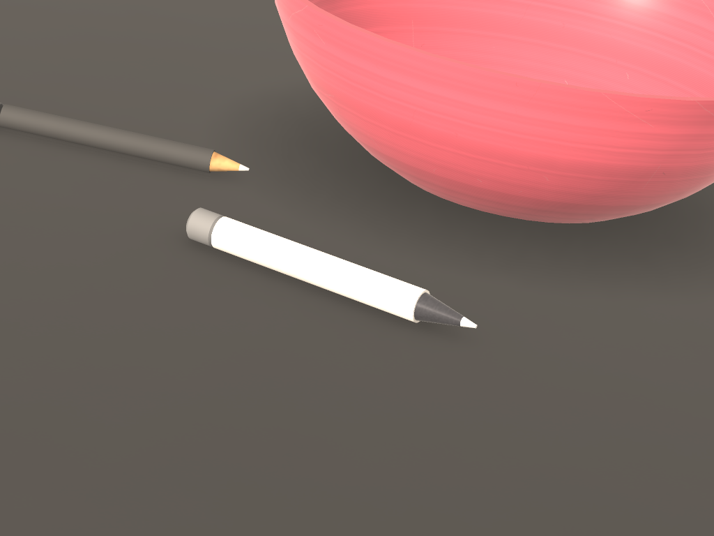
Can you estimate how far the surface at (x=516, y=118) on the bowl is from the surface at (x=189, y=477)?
7.7 inches
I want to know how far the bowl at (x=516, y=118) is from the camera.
27.9 inches
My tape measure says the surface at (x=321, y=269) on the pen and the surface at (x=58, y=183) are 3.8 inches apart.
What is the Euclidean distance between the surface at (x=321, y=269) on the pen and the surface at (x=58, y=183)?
3.8 inches
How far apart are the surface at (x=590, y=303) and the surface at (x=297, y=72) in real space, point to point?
8.2 inches
